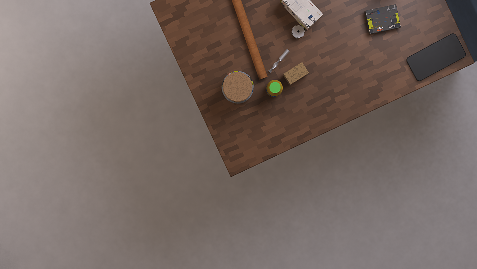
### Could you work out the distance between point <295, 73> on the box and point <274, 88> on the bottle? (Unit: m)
0.09 m

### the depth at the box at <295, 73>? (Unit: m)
2.8 m

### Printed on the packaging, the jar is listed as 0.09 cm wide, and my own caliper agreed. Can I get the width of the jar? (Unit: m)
About 0.09 m, going by the photo. Is 0.09 cm a typo?

